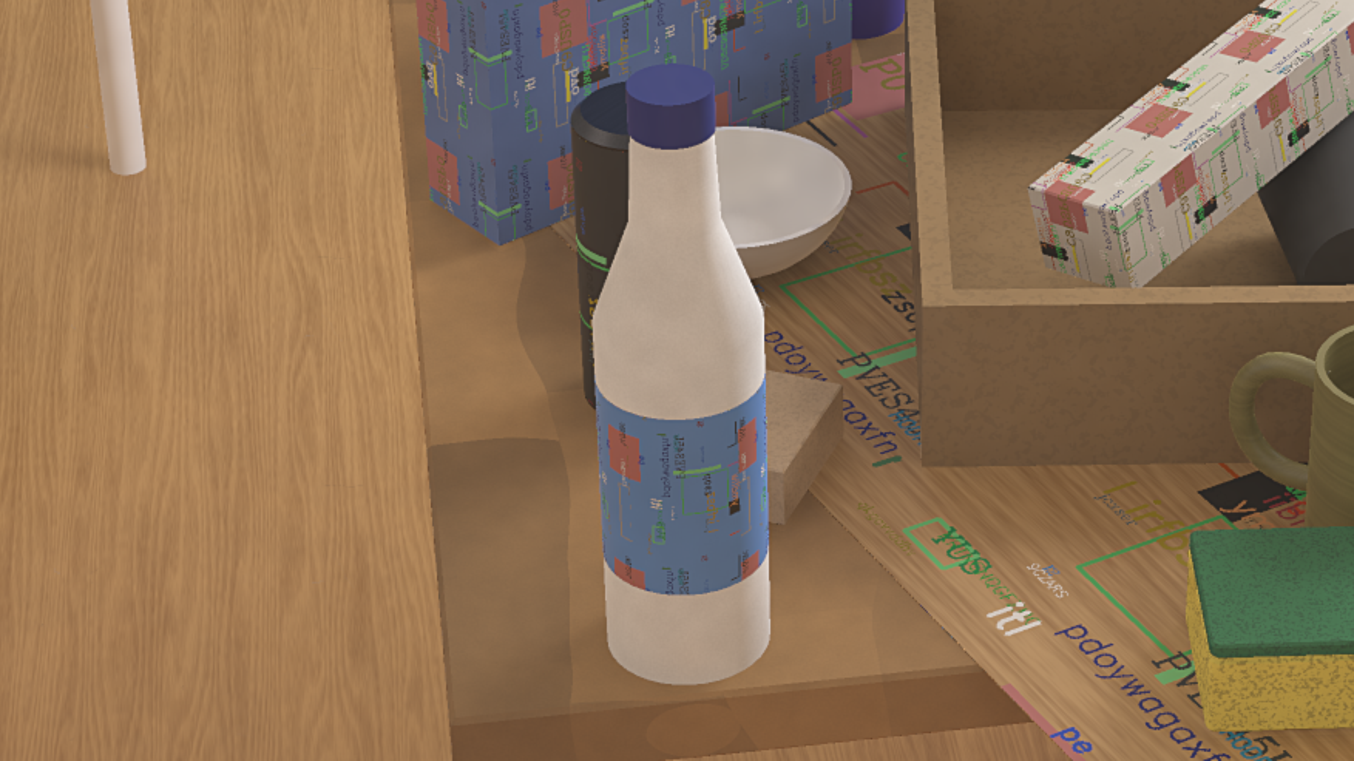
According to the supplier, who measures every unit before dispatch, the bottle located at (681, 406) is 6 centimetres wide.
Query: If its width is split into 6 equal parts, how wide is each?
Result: 1 centimetre
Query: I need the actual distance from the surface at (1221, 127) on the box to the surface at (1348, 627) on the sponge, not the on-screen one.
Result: Approx. 26 centimetres
